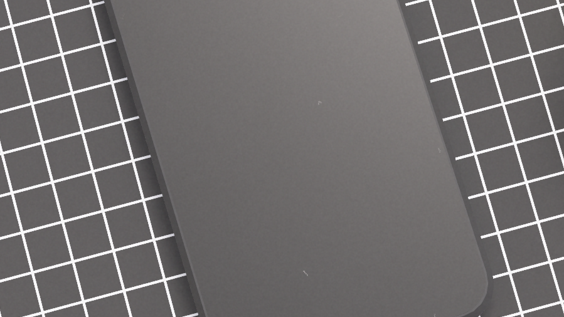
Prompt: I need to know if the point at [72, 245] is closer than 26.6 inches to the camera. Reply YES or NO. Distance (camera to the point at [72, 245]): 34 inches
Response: NO

